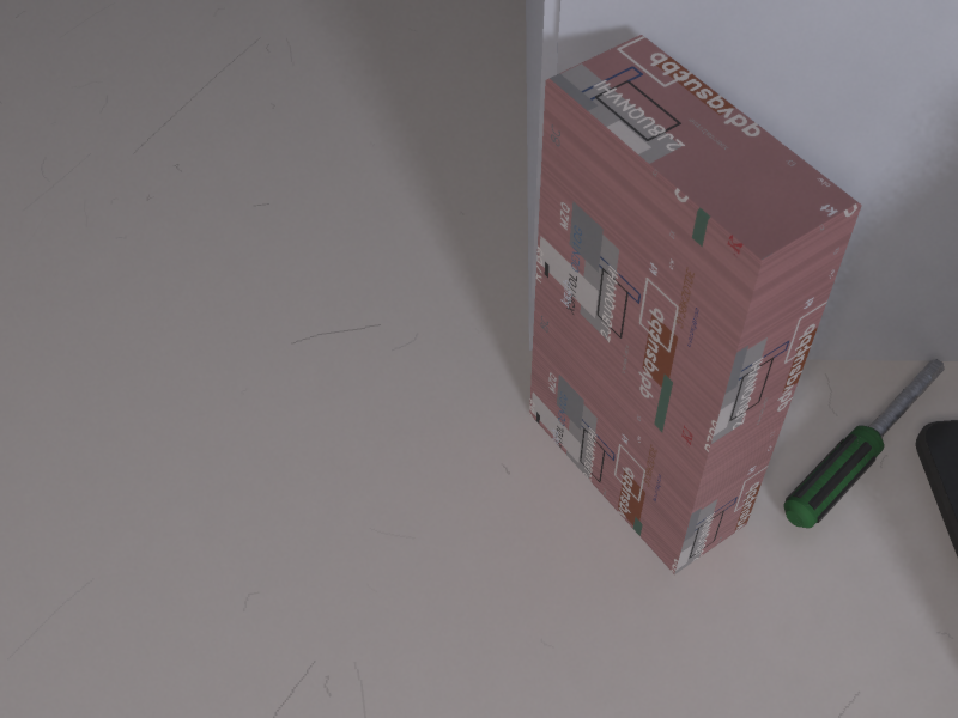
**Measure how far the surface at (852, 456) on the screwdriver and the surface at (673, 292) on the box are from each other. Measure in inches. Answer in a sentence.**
I'd say 6 inches.

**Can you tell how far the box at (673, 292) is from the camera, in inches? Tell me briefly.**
Close to 13 inches.

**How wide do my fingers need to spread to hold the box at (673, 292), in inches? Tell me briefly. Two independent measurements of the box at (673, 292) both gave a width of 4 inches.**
4 inches

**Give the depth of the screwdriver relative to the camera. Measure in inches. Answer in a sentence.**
That's 18 inches.

